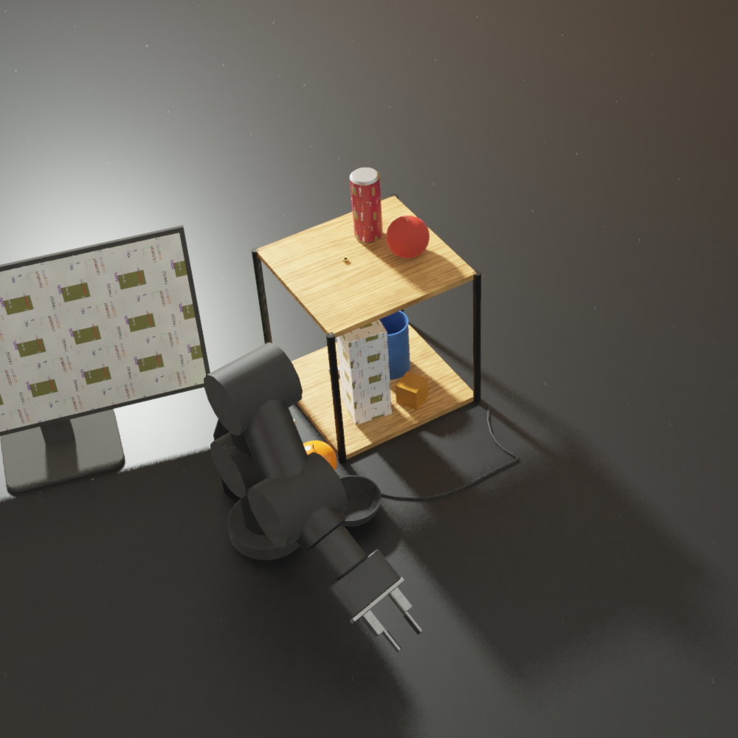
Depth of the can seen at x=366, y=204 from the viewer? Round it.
2.4 metres.
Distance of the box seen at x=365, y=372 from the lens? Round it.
2.4 metres.
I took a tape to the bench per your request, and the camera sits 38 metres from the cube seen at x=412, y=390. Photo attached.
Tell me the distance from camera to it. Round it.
It looks closer to 2.5 metres, so I'd double-check that 38 metres.
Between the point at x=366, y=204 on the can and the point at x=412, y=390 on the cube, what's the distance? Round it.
0.4 metres.
